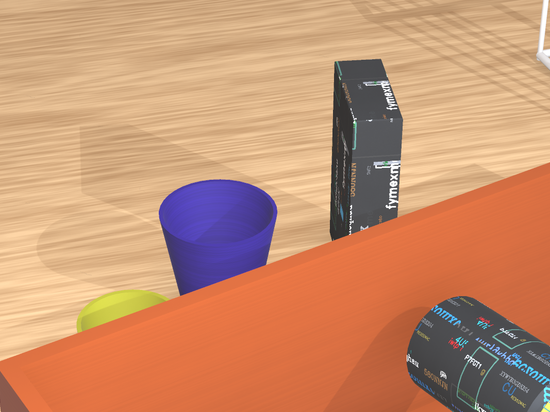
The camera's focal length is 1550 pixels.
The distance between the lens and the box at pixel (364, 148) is 114 centimeters.
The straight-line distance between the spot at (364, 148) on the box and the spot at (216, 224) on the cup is 15.7 centimeters.
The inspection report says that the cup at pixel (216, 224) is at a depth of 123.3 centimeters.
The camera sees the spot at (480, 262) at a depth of 106.5 centimeters.
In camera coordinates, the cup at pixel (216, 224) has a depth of 123.3 centimeters.
